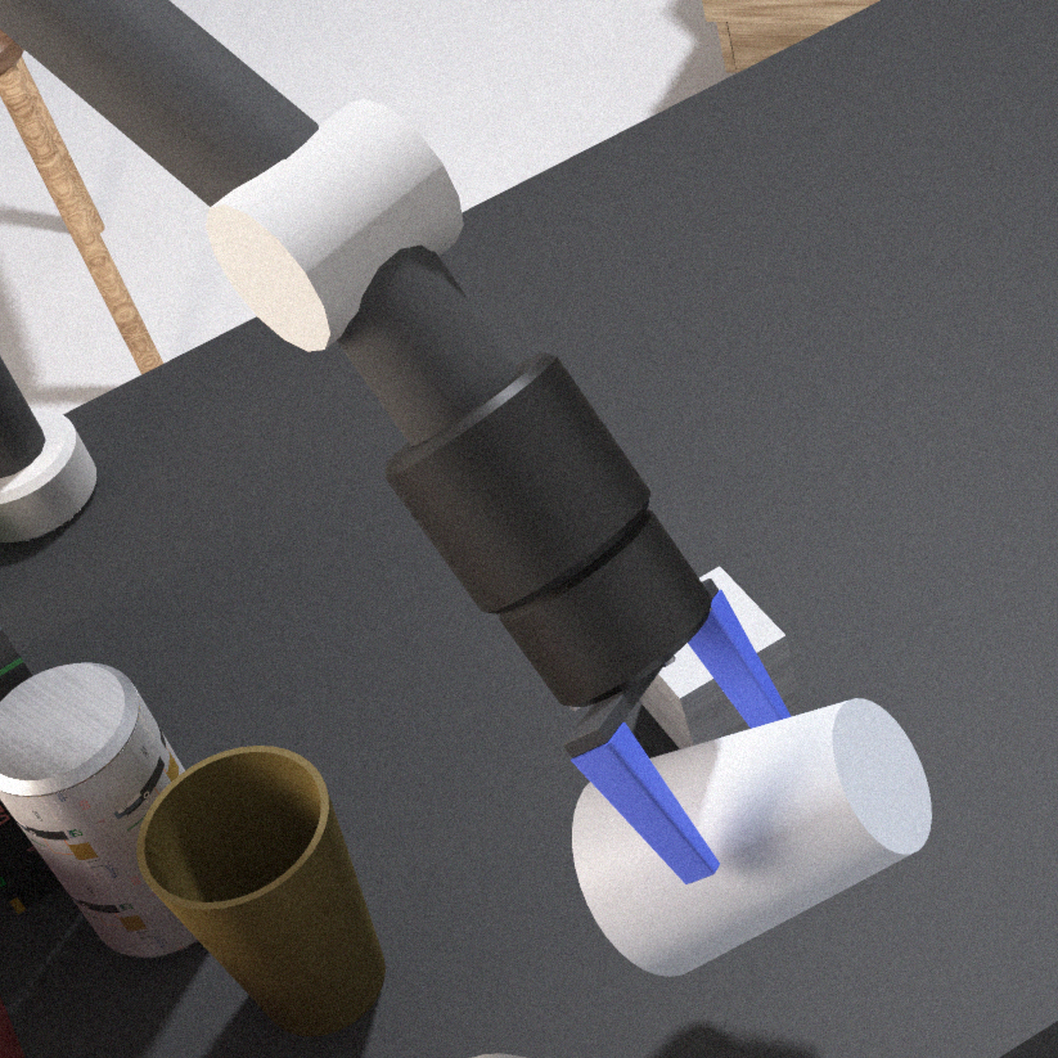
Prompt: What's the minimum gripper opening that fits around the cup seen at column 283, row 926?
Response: Approximately 6.7 cm.

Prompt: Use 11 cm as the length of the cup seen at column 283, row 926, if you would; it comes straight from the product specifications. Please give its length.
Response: 11 cm.

